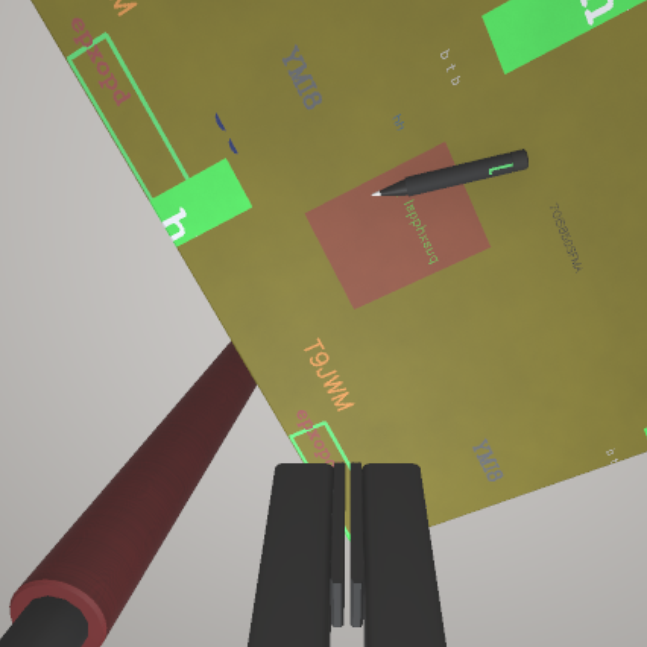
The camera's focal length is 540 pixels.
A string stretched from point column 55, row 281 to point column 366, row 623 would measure 127.7cm.
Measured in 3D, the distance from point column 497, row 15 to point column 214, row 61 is 17.5cm.
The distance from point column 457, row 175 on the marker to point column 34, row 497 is 143.9cm.
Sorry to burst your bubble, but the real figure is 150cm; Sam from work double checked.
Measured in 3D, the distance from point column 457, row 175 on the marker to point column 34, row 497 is 150cm.
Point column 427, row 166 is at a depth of 36.3cm.
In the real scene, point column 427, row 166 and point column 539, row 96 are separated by 8.2cm, point to point.
